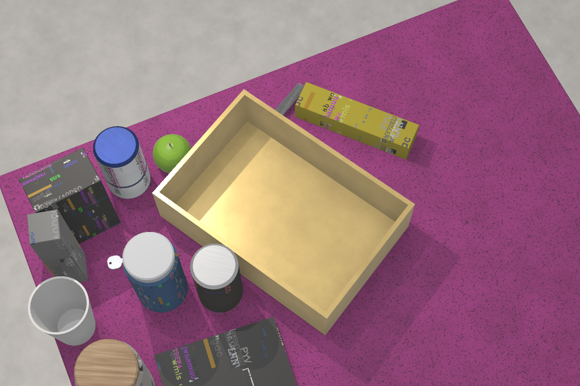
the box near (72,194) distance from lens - 1.3 m
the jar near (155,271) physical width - 0.07 m
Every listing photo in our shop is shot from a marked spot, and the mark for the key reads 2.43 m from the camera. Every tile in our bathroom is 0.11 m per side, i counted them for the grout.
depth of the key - 2.43 m
